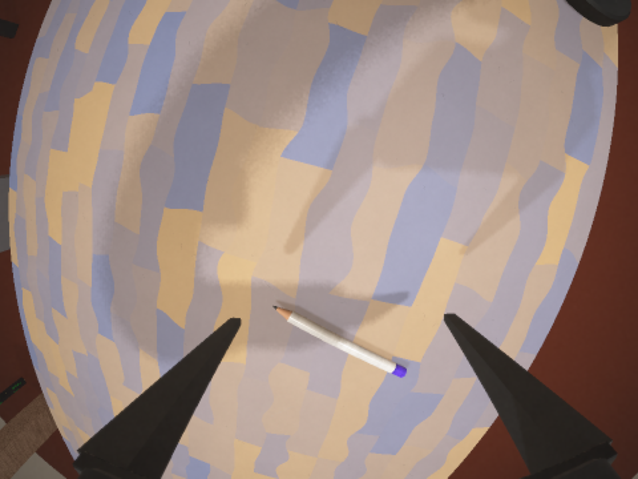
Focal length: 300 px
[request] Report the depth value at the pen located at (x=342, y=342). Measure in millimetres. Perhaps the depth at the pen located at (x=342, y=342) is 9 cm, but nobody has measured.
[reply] 180
